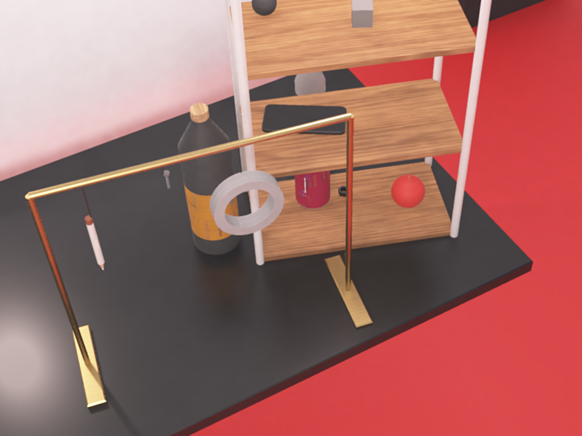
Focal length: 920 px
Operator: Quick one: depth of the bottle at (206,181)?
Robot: Looks like 1.55 metres.
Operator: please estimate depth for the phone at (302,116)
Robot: The depth is 1.6 metres.
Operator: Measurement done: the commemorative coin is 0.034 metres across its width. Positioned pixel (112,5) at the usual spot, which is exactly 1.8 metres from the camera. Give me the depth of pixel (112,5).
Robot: 1.8 metres.
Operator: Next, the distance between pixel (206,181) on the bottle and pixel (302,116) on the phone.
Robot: 0.2 metres
